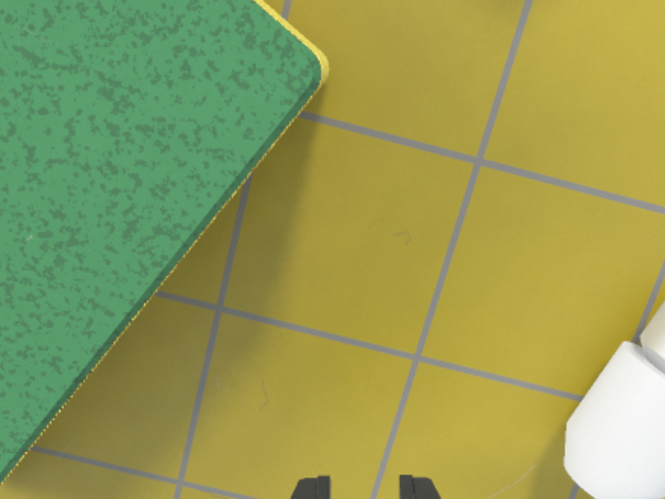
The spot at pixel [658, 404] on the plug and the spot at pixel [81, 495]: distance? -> That's roughly 117mm.
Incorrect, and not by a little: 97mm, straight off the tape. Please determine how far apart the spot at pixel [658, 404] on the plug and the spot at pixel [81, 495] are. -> 97mm
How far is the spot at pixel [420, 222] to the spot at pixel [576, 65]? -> It comes to 32mm.
